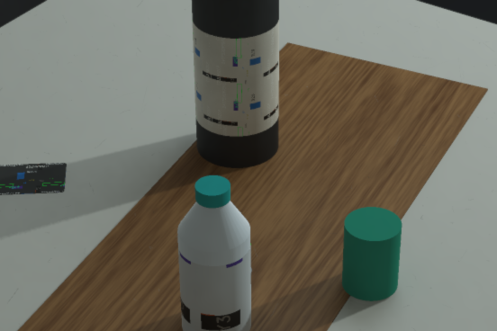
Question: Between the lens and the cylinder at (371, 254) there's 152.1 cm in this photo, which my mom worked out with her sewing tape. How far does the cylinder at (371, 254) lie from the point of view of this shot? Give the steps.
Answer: Depth ≈ 152.1 cm (given)
No estimate is needed, so the answer is 152.1 cm.
